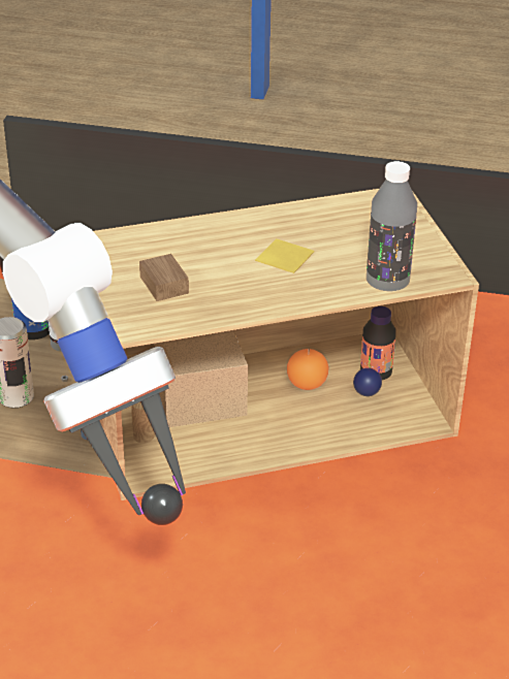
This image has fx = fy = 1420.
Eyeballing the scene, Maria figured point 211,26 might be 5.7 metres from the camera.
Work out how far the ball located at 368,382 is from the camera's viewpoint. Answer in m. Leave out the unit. 2.08
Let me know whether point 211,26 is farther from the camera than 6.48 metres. No
